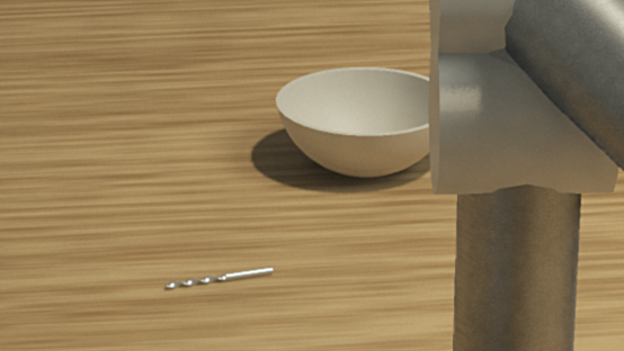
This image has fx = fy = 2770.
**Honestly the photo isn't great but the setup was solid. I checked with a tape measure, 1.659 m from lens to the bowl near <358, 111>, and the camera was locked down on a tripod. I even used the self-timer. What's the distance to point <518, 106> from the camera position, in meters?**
1.074 m

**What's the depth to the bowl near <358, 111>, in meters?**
1.659 m

